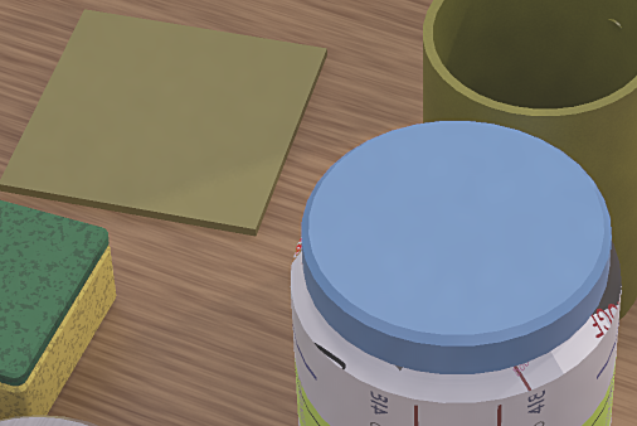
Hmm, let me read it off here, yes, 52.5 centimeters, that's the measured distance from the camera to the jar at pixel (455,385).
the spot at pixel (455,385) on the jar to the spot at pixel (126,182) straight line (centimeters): 20.1
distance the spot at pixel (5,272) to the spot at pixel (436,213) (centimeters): 15.2
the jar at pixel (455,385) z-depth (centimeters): 52.5
